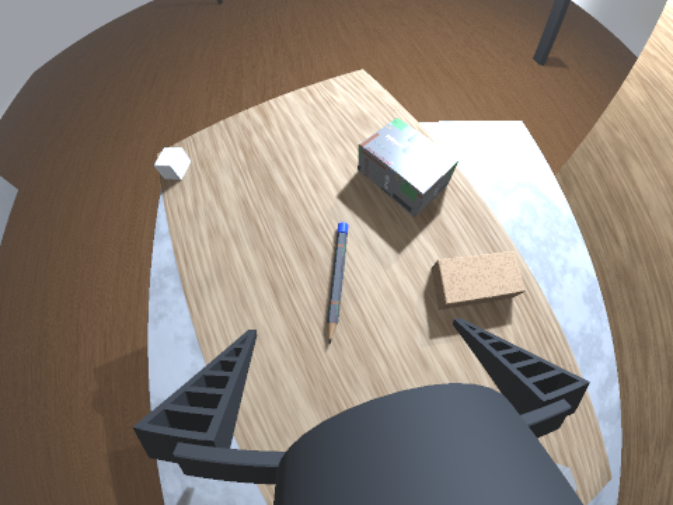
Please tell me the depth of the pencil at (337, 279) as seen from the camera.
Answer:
The depth of the pencil at (337, 279) is 257mm.
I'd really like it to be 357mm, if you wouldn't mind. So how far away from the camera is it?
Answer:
Along the camera's viewing axis, the pencil at (337, 279) is 257mm out.
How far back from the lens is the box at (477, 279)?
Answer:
The distance from the camera to the box at (477, 279) is 237mm.
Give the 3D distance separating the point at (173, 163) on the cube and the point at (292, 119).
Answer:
The direct distance between the point at (173, 163) on the cube and the point at (292, 119) works out to 157mm.
